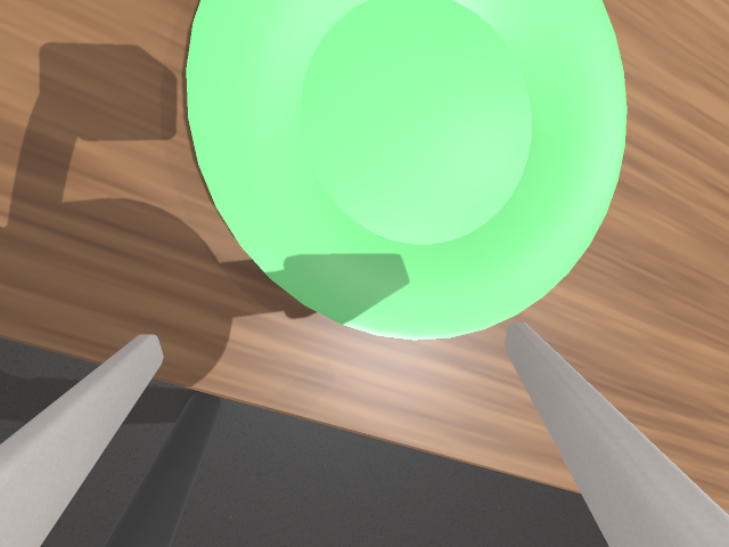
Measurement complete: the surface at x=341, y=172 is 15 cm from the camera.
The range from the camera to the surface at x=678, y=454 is 20.5 cm.
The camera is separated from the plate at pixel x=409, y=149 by 15.5 cm.
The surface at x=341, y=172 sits 15 cm from the camera.
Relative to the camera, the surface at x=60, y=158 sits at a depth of 13.2 cm.
